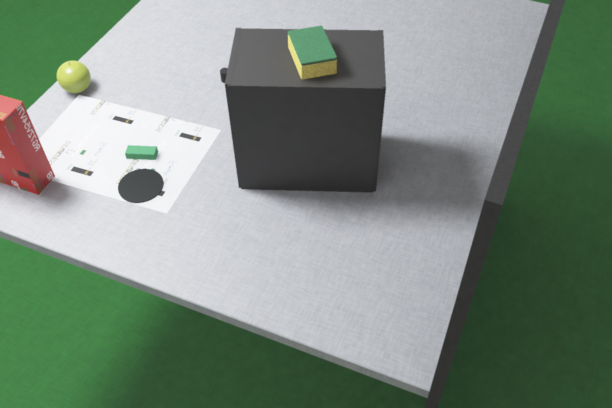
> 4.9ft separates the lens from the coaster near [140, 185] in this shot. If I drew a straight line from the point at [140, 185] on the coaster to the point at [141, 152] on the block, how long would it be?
0.3ft
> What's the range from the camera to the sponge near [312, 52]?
4.1ft
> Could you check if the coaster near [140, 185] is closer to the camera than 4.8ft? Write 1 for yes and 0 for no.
0
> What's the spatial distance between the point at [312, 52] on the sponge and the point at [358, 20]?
2.3ft
